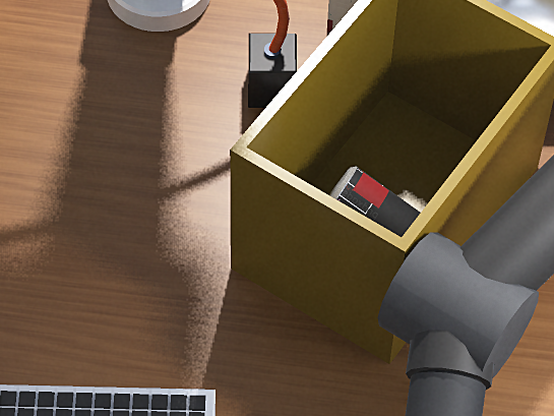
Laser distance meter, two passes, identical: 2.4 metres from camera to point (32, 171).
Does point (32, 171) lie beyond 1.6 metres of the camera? yes
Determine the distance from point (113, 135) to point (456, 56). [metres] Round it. roughly 0.4 metres
